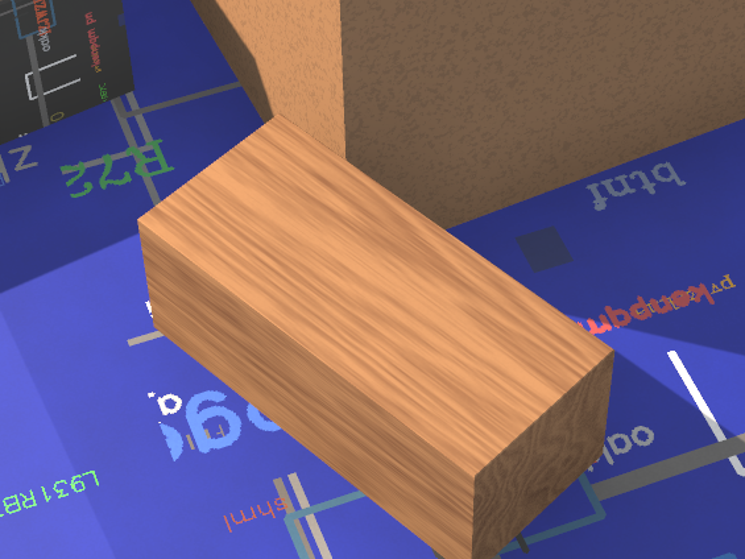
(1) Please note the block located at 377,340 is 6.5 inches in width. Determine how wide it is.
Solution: I'll go with the given 6.5 inches.
